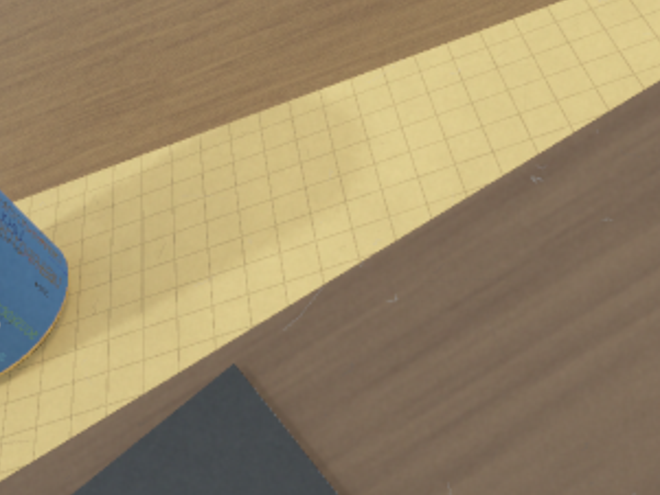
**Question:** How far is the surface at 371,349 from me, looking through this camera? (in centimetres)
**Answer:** 17.4

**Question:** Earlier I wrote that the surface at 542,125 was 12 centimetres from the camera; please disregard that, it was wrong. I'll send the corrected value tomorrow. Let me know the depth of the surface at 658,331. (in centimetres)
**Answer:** 15.5

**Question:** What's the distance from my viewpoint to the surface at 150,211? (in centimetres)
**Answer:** 23

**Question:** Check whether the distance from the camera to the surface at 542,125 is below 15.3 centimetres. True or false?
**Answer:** false

